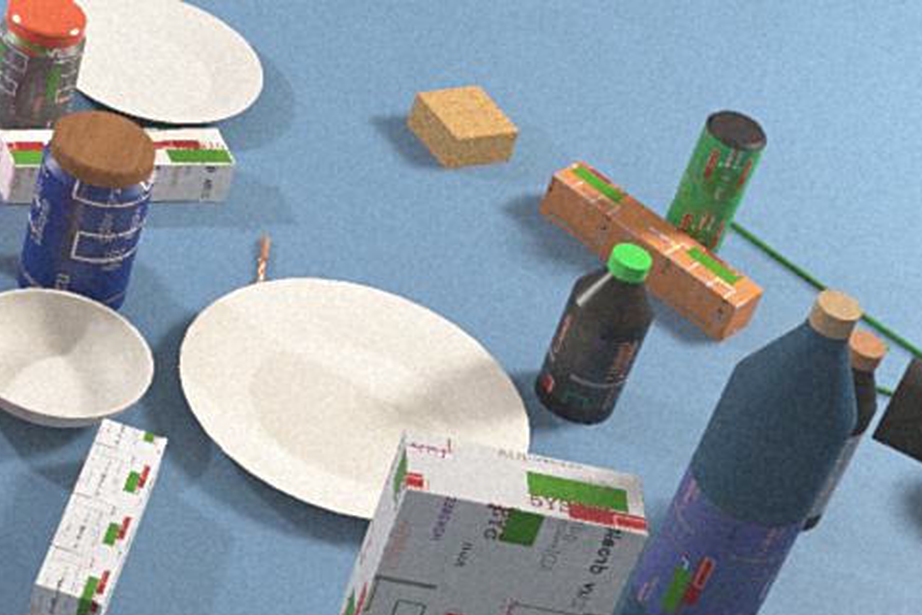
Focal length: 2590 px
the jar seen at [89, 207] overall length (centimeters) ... 13
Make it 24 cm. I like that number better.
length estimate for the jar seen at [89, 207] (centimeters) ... 13
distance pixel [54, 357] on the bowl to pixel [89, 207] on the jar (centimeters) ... 11
